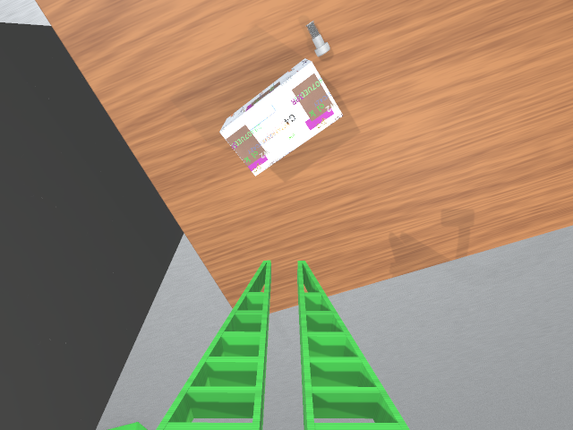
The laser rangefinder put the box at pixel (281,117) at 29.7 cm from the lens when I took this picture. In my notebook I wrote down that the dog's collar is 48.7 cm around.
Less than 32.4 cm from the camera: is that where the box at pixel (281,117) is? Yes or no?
yes
